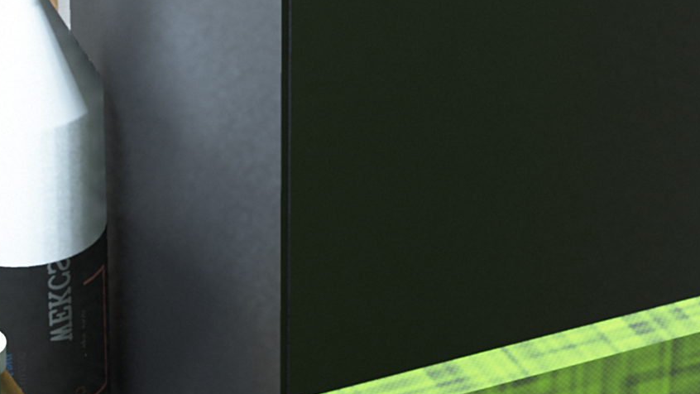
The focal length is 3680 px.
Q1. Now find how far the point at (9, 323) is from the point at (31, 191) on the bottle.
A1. 0.08m or so.

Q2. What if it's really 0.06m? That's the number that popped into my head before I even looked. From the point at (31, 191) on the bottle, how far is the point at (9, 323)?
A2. I'd say 0.08m.

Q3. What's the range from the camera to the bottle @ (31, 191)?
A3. That's 1.82m.

